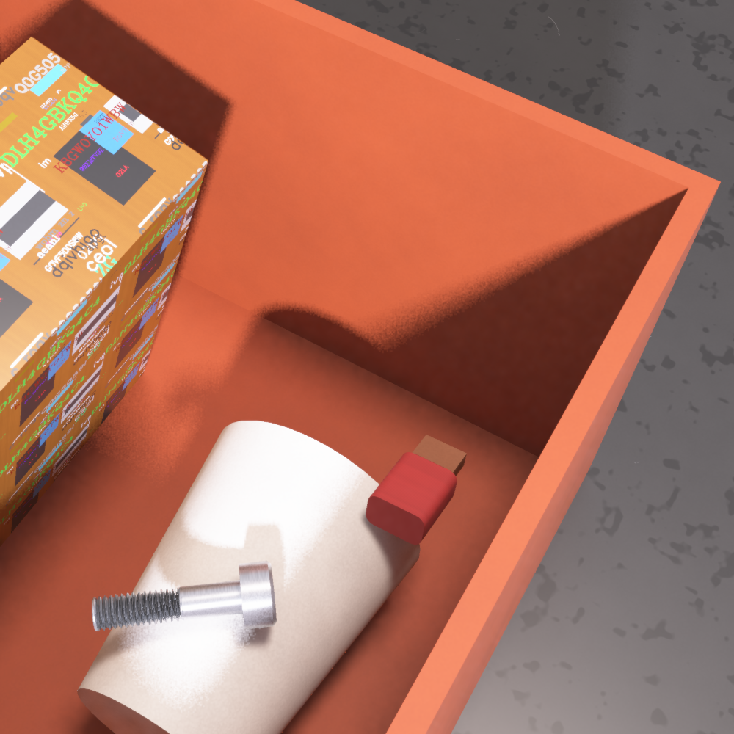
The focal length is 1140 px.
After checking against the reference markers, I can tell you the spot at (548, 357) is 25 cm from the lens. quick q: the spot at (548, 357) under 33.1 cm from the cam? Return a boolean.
True
